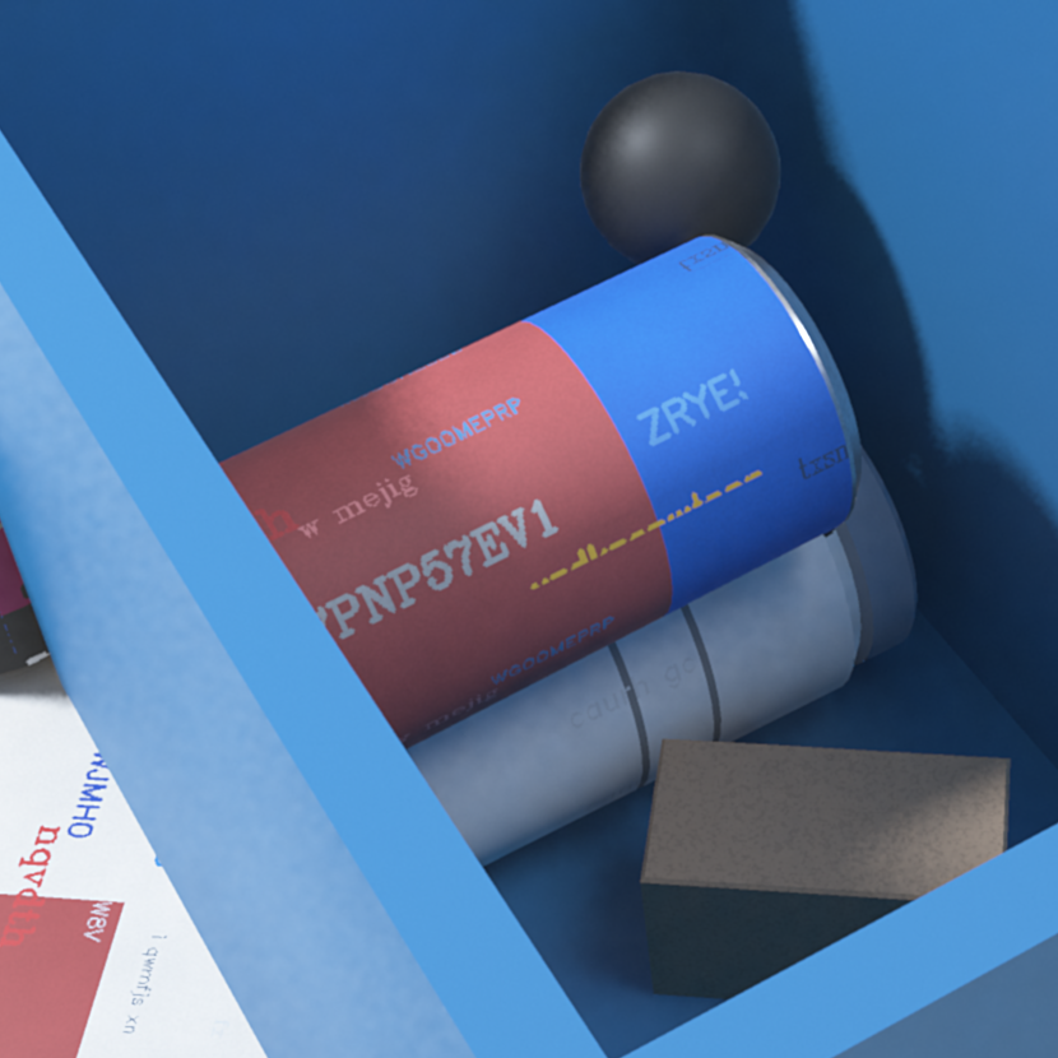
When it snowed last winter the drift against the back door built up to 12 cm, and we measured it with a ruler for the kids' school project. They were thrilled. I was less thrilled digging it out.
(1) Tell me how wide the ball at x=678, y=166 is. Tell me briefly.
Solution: Edge to edge, the ball at x=678, y=166 spans 4.2 cm.
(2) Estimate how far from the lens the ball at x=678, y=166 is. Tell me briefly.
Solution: Seen from the camera, the ball at x=678, y=166 lies at a depth of 53.6 cm.
